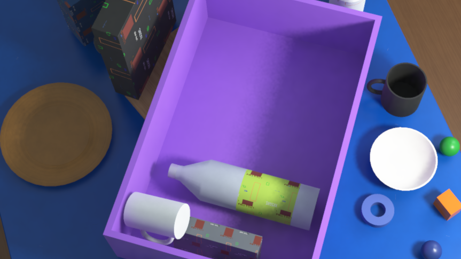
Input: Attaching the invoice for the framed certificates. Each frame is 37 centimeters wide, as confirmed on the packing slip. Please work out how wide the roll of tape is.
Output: My estimate is 7 centimeters.
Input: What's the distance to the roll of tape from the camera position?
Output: About 176 centimeters.
